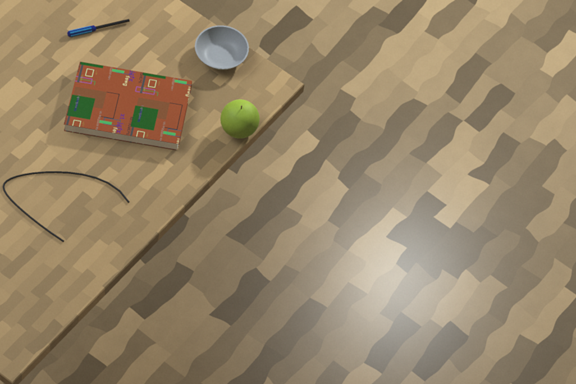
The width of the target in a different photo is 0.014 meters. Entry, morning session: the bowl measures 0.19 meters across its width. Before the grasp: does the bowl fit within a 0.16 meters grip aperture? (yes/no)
No
